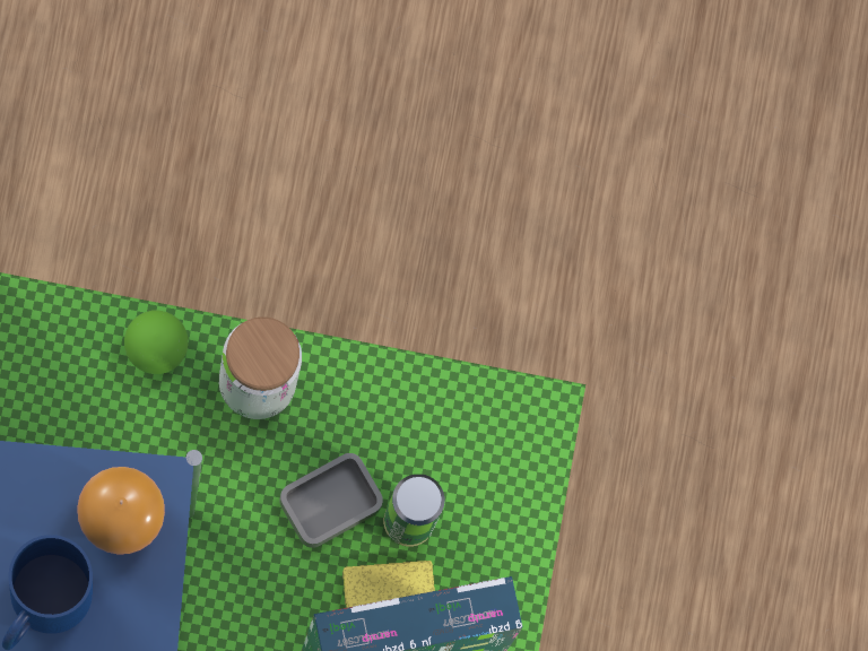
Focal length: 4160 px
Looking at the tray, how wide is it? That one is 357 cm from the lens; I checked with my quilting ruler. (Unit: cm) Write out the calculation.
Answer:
Distance from the camera = 357.0 cm (from the question)
Edge pixels: (291, 522), (371, 478)
Size in the image = sqrt((371 - 291)^2 + (522 - 478)^2) = 91 px
Physical size = distance from the camera * size in the image / focal length = 357.0 * 91 / 4160 = 7.8 cm
